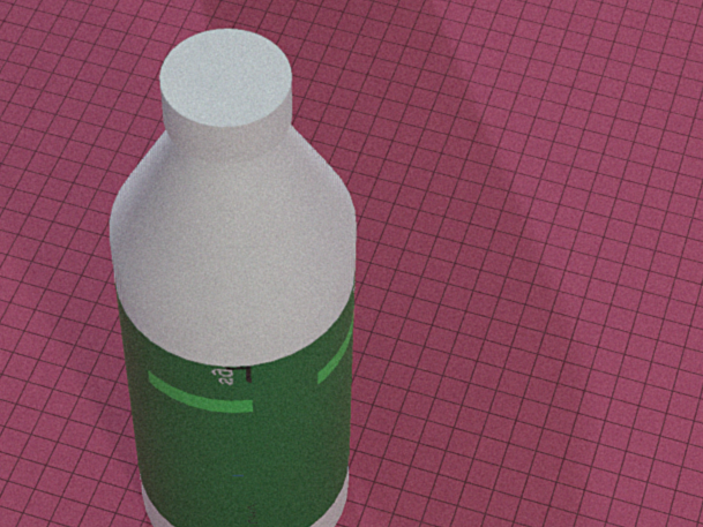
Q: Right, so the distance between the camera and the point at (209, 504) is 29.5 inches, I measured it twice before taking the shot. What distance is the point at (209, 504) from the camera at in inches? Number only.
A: 29.5
